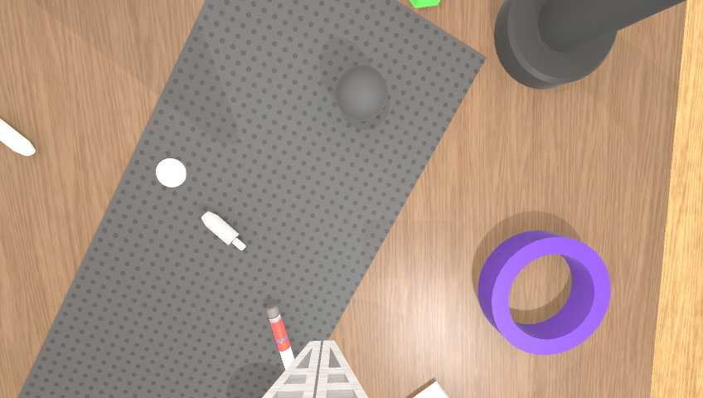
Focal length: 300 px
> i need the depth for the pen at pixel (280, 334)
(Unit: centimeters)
25.3 centimetres
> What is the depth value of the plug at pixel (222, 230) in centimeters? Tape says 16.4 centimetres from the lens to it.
16.4 centimetres
